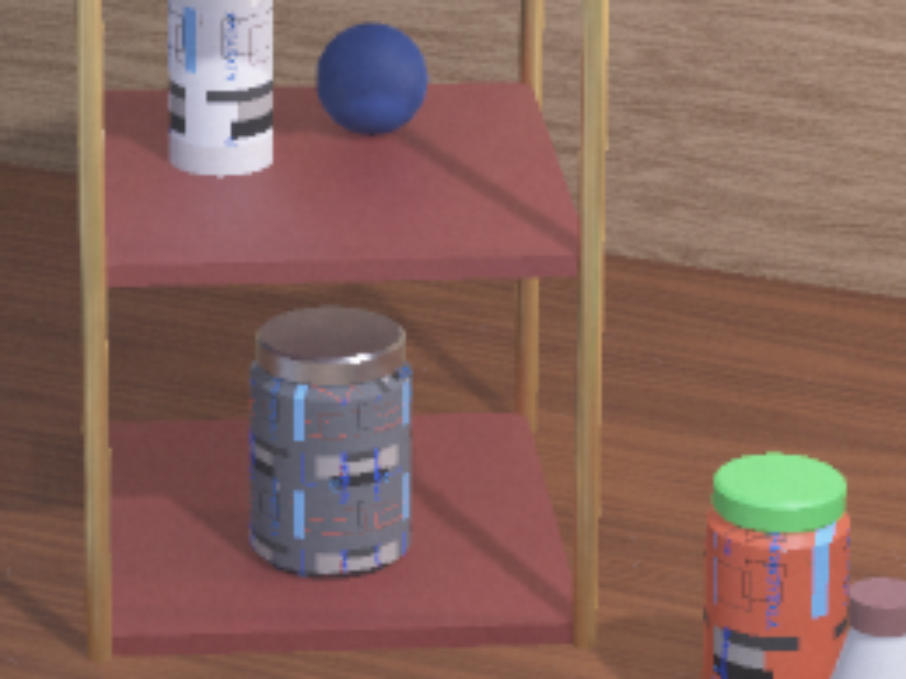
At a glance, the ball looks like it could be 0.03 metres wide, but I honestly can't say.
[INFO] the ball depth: 2.03 metres
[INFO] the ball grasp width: 0.06 metres
